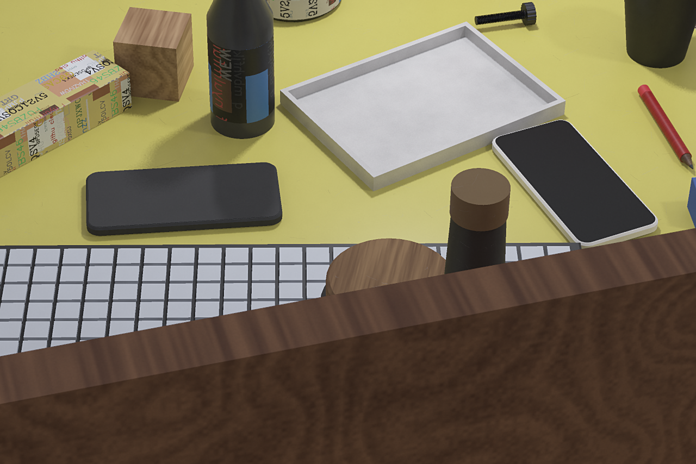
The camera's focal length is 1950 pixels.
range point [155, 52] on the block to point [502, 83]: 0.28m
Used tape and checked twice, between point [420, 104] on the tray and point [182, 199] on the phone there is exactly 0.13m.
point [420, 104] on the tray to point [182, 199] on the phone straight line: 0.13m
